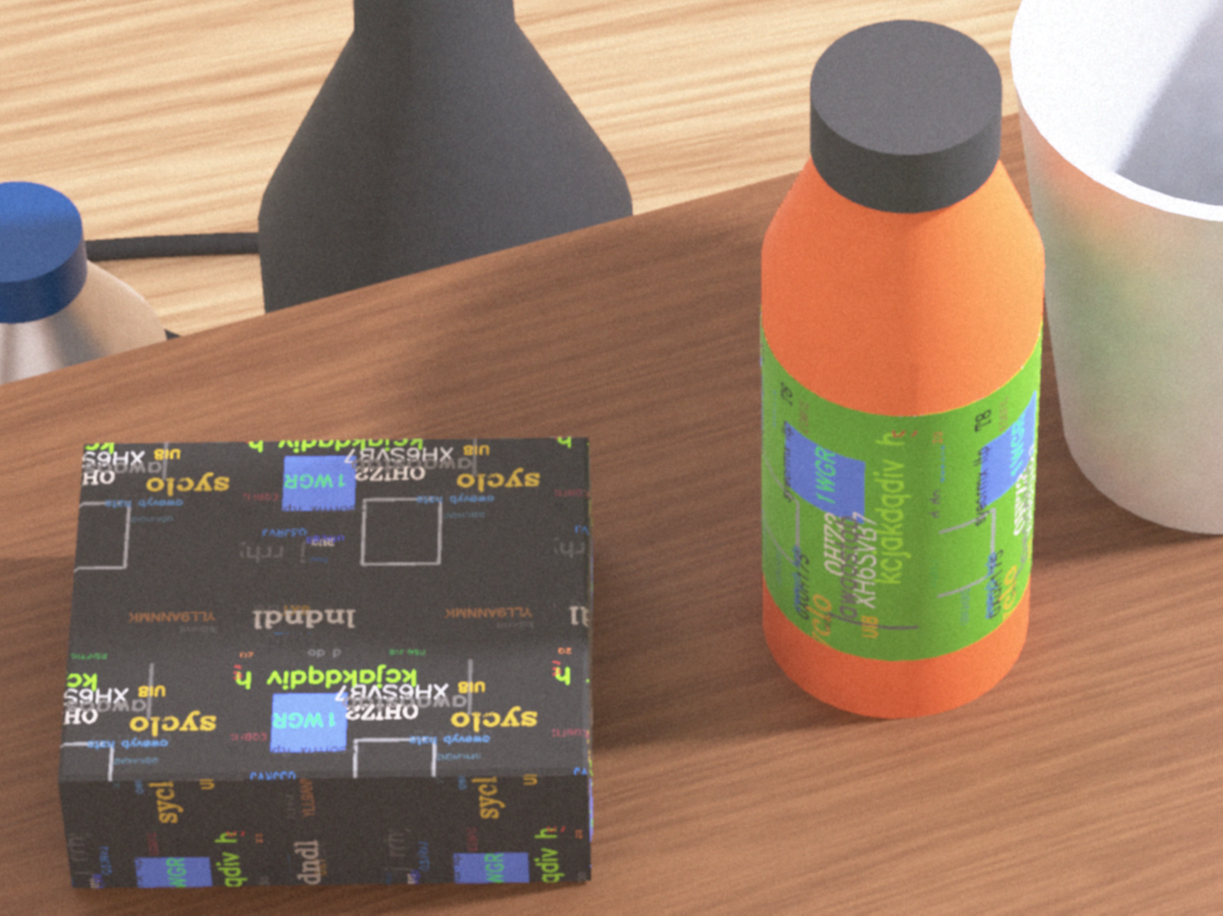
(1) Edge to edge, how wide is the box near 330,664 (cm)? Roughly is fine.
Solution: 9 cm
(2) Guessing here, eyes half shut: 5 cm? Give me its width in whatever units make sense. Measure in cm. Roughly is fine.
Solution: 9 cm
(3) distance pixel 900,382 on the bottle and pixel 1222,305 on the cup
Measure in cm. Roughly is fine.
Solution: 7 cm
